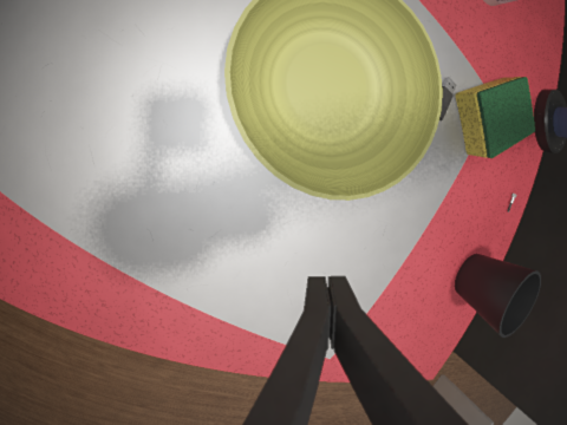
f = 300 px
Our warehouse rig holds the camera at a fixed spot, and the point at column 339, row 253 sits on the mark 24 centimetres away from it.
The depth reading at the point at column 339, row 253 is 24 centimetres.
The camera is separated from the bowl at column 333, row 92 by 20 centimetres.
